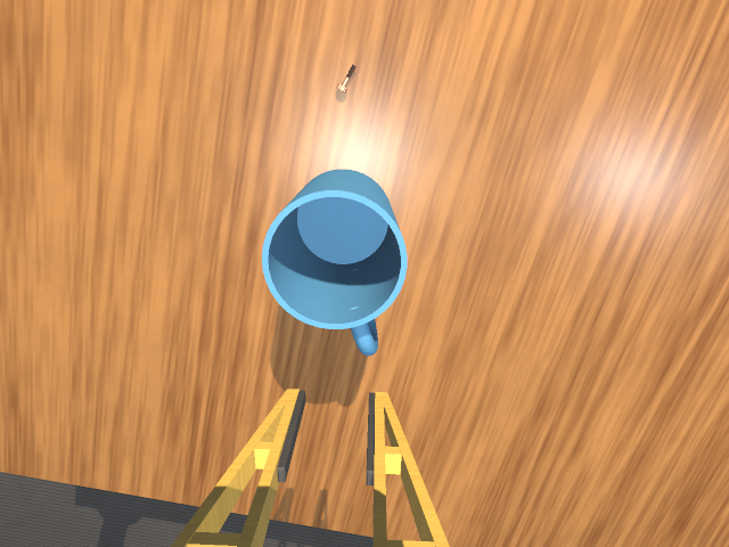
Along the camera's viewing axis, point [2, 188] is 299 mm out.
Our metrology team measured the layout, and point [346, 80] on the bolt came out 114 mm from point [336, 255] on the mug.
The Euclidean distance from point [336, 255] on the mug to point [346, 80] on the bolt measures 114 mm.
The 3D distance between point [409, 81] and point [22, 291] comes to 312 mm.
